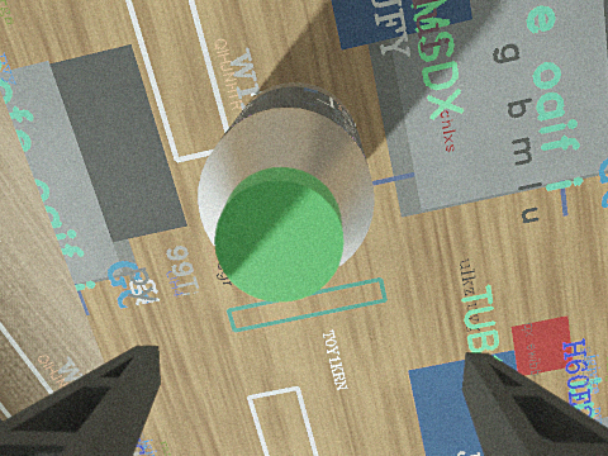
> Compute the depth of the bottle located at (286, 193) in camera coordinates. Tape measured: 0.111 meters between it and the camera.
0.111 meters
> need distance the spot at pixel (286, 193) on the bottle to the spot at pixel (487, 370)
0.044 meters
